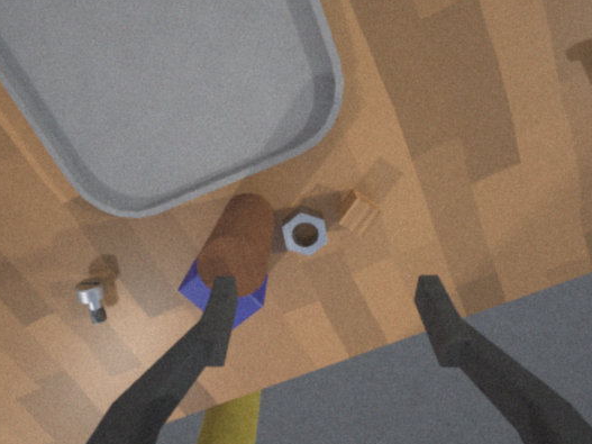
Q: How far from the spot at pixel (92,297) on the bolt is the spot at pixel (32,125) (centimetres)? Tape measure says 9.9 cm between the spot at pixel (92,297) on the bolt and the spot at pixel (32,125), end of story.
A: 9.9
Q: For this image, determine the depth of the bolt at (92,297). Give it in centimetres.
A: 20.7
